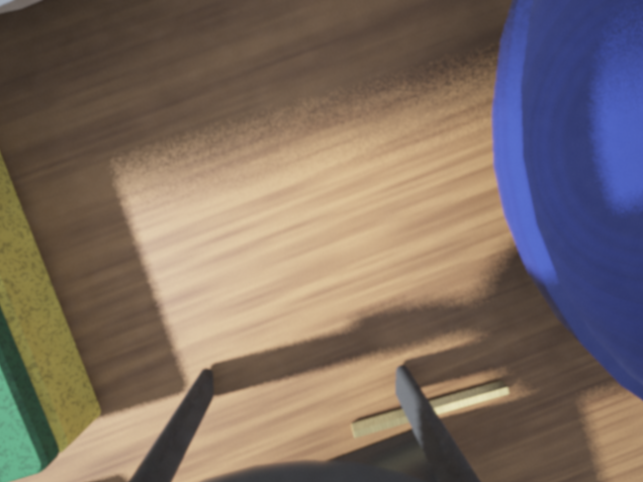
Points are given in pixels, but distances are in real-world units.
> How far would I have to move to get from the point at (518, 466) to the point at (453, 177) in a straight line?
~116 mm.
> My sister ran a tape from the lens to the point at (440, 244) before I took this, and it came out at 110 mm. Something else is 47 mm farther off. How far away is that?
157 mm.
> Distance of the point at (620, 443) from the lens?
~122 mm.
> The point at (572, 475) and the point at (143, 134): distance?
~212 mm.
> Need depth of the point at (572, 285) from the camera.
~96 mm.
